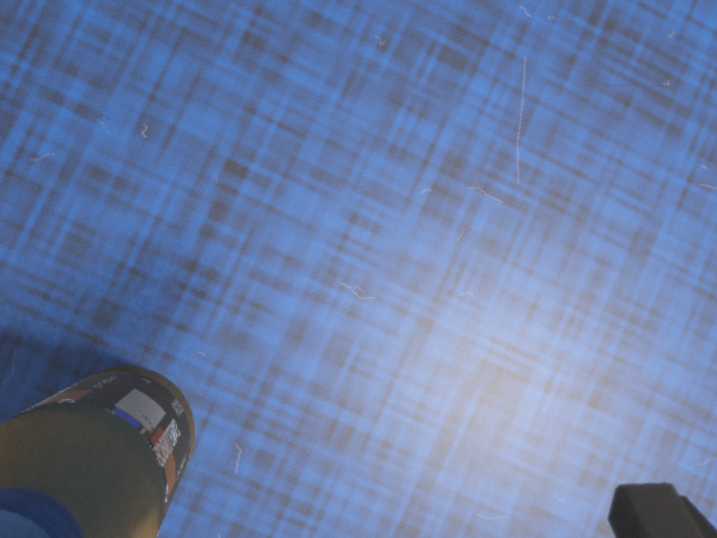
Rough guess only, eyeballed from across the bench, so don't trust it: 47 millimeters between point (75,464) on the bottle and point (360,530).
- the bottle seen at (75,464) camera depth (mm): 146
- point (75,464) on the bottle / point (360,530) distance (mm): 138
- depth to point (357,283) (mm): 257
